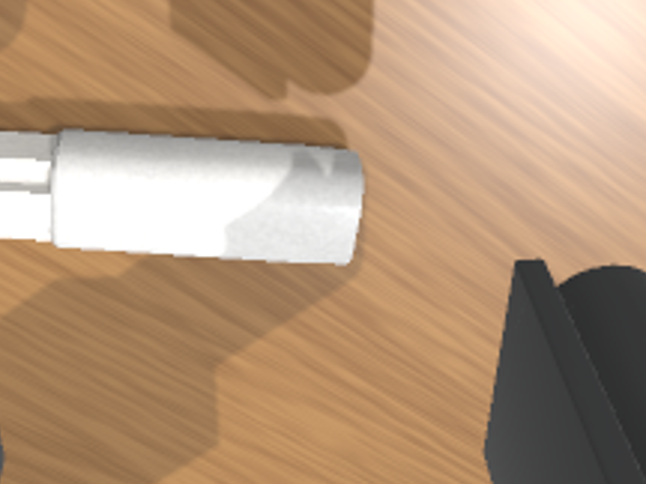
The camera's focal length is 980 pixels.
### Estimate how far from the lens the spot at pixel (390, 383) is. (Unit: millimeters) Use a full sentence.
The depth of the spot at pixel (390, 383) is 151 mm.

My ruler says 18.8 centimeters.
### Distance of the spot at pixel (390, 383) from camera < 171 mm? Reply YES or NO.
NO

